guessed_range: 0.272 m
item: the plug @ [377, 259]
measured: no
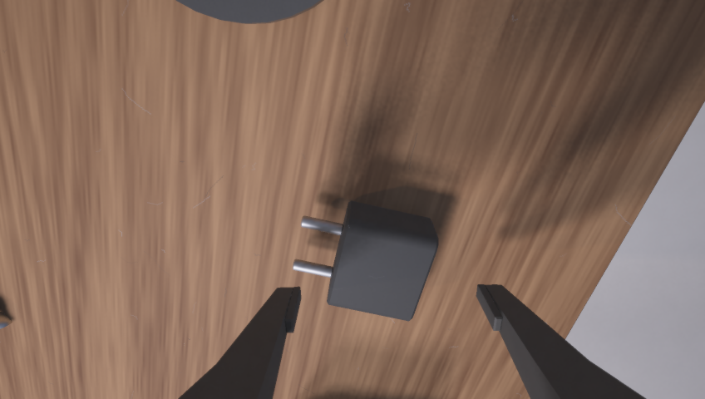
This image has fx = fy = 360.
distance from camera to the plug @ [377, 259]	0.126 m
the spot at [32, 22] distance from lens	0.122 m
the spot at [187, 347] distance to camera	0.174 m
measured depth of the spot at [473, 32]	0.118 m
